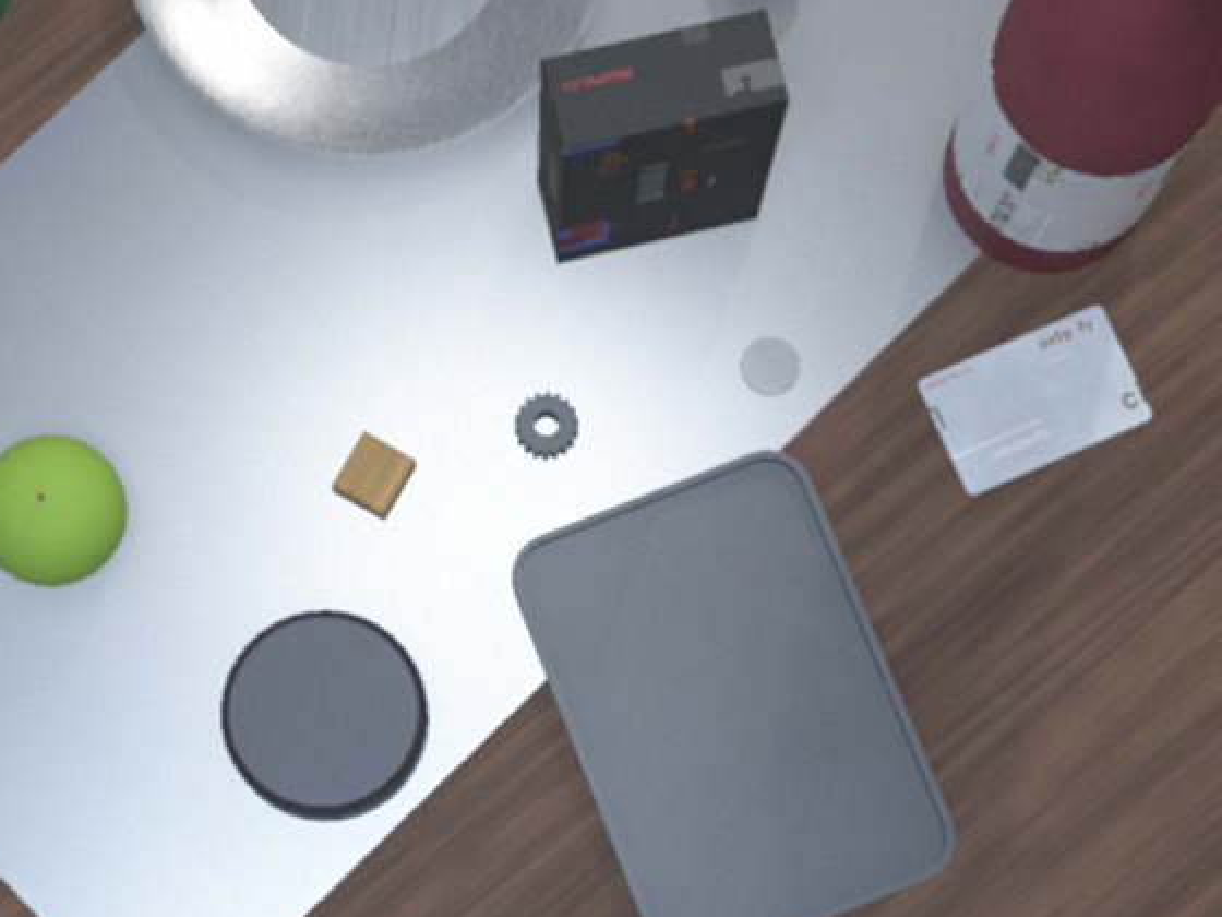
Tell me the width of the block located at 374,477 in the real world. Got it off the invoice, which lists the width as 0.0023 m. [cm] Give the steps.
0.0023 m can't be right, so I'll go by the picture.
Depth ≈ 146.8 cm
Edge pixels: (347, 460), (402, 492)
Apparent span = √((402 − 347)² + (492 − 460)²) = 64 px
Focal length ≈ 3530 px
Real span = depth × apparent span / focal length = 146.8 × 64 / 3530 = 2.7 cm
